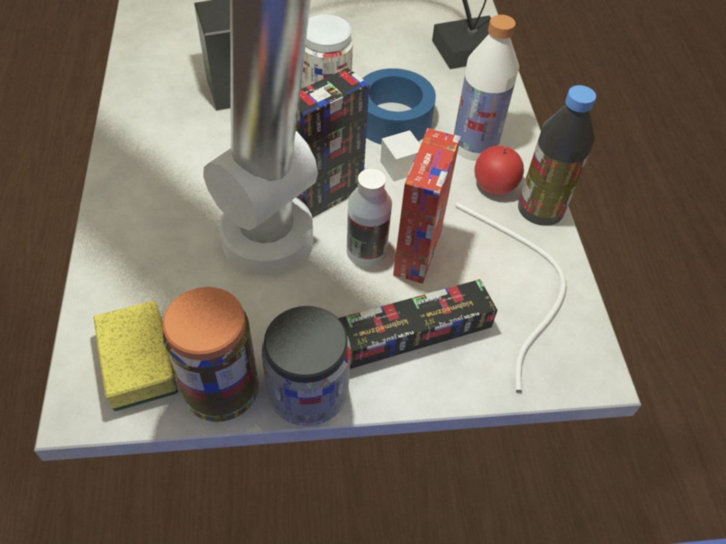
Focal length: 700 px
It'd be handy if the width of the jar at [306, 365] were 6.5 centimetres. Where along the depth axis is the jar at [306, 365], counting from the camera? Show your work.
Real size ≈ 8.2 cm
Edges: (263, 365), (349, 365)
Size in pixels = 349 − 263 = 86 px
Distance from the camera = focal length × real size ÷ size in pixels = 700 × 8.2 ÷ 86 = 66.7 cm
